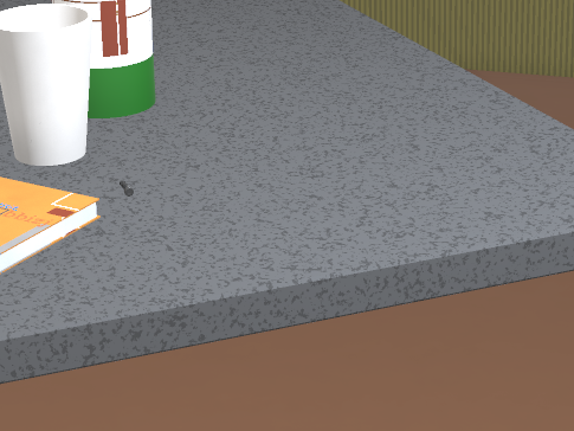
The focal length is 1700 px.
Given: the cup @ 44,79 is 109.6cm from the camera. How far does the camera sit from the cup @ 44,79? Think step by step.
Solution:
Distance from the camera: about 109.6 cm (given)
There's nothing to calculate: the depth is 109.6 cm.
